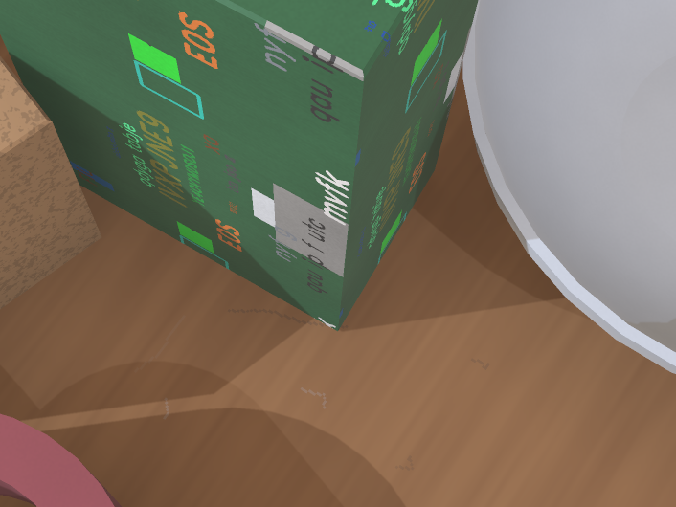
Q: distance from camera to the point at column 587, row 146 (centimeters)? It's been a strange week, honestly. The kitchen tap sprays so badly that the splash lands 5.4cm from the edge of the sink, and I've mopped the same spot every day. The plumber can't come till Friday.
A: 37.6cm
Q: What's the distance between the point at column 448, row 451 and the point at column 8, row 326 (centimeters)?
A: 12.8cm
